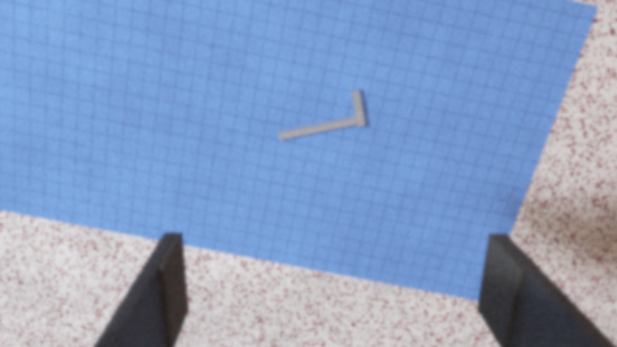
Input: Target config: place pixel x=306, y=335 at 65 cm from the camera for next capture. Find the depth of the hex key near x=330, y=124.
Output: 36.6 cm
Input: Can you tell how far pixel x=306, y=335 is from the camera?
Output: 43.9 cm
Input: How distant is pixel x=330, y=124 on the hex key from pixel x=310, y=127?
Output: 1.6 cm
